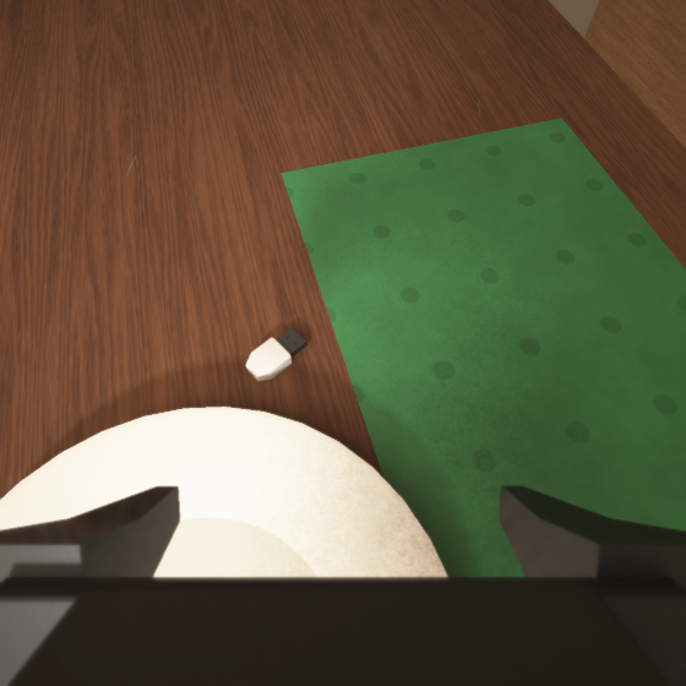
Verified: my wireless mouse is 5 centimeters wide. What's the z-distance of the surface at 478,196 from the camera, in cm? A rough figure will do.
~31 centimeters
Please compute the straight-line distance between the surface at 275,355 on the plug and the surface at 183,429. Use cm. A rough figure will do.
~6 centimeters
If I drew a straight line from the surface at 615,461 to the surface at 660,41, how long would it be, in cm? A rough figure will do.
~220 centimeters
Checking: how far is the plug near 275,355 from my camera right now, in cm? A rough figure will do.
~24 centimeters
